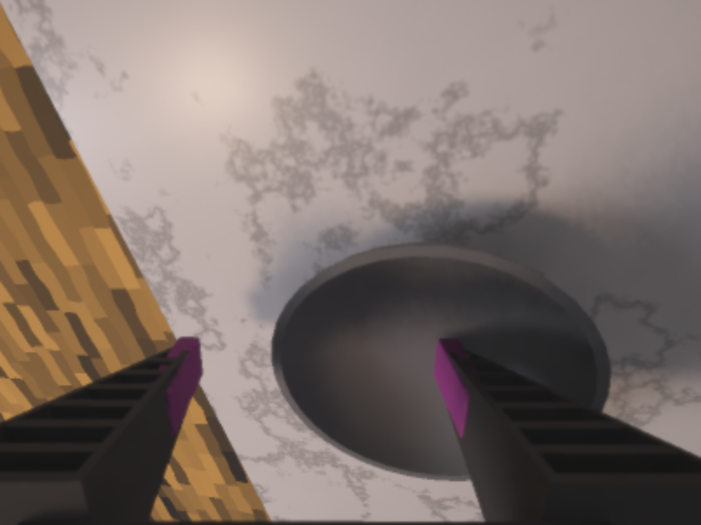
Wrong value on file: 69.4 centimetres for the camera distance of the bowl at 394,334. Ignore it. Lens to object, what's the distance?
Roughly 13.7 centimetres.
